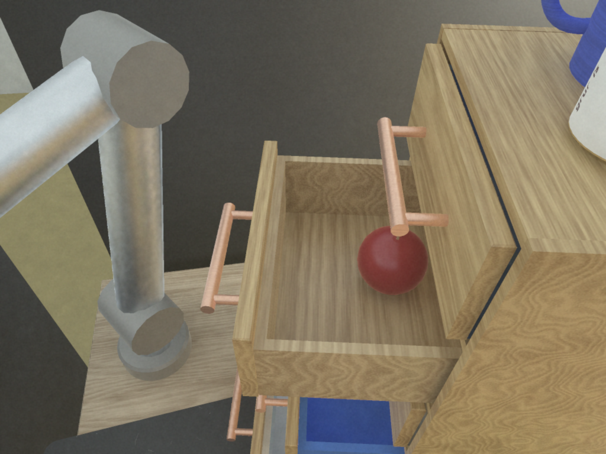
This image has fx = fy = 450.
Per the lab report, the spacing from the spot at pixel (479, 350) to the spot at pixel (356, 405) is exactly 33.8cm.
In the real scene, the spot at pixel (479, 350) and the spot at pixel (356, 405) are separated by 33.8cm, point to point.
